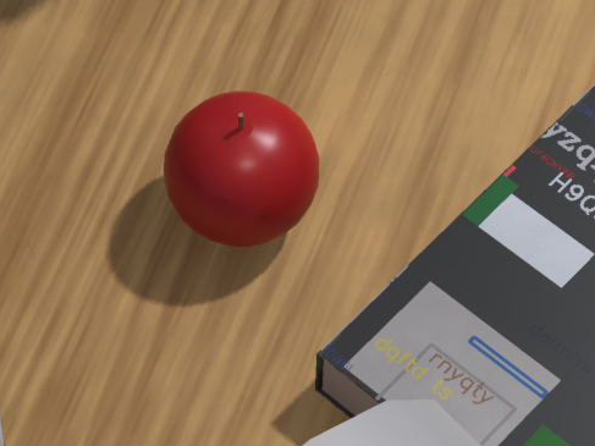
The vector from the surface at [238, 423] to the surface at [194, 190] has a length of 4.2 inches.
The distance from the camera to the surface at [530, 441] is 38.3 inches.
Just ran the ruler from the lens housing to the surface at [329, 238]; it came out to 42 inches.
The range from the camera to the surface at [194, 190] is 40.2 inches.
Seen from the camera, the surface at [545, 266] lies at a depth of 40.1 inches.
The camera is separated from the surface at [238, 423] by 40 inches.
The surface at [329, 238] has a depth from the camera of 42 inches.
